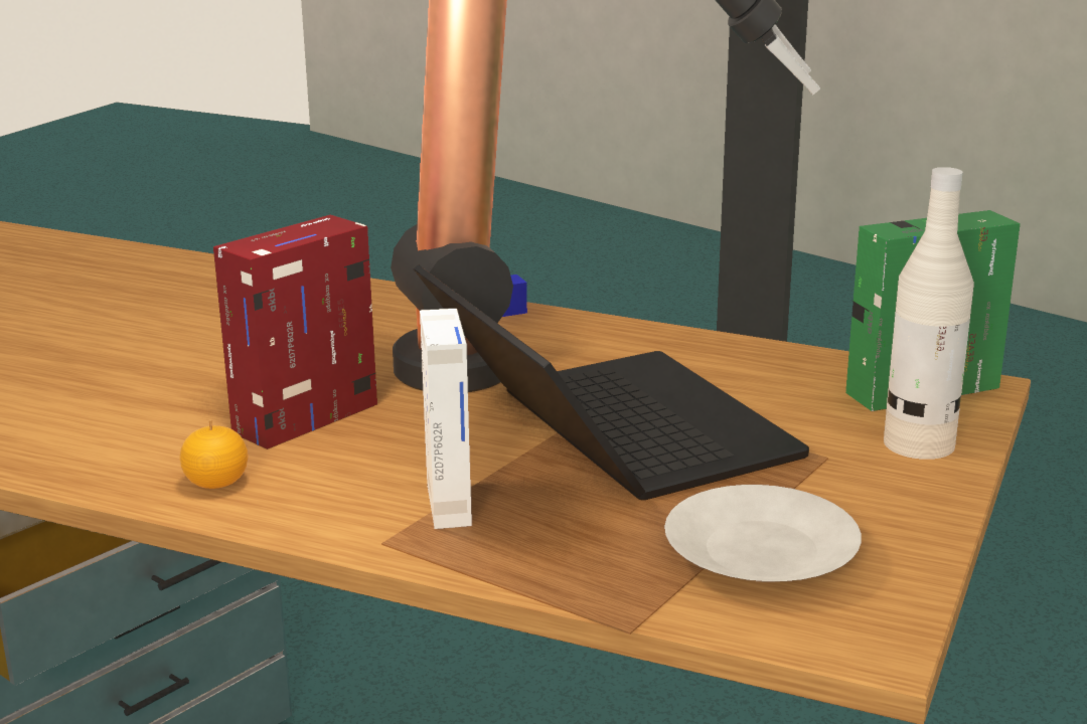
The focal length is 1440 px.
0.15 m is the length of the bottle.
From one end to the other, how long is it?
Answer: 0.15 m.
